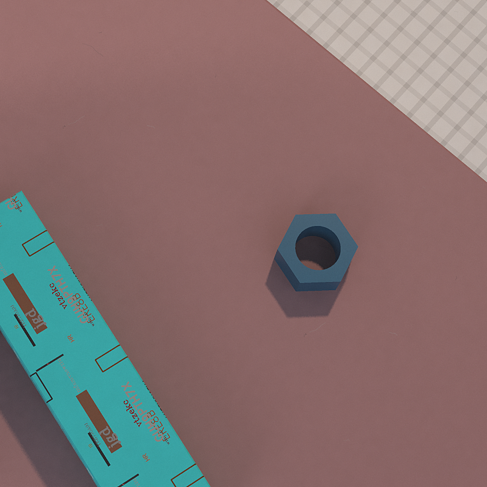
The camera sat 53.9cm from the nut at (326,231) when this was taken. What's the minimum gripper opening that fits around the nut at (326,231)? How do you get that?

Depth = 53.9 cm (as stated)
Opposite edges: (284, 236), (346, 268)
Span in pixels = √((346 − 284)² + (268 − 236)²) = 70 px
Focal length ≈ 1320 px
True span = depth × span in pixels / focal length = 53.9 × 70 / 1320 = 2.9 cm
